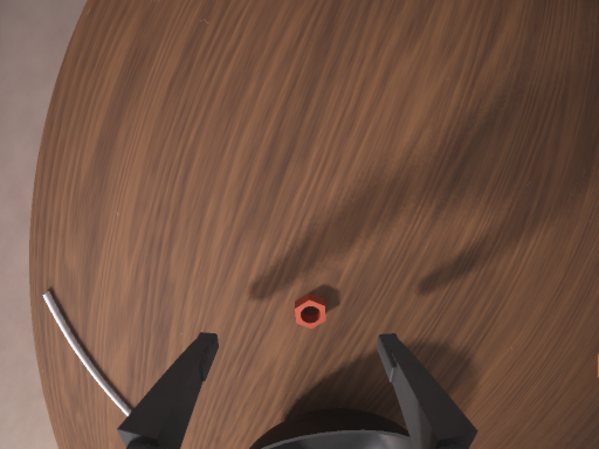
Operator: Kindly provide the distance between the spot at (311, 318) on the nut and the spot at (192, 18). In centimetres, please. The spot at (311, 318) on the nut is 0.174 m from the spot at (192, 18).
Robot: 17.4 cm
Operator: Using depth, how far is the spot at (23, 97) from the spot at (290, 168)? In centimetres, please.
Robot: 45.9 cm
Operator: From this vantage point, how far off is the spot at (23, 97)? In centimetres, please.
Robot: 30.1 cm
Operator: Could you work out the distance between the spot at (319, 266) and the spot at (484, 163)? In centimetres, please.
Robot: 10.9 cm
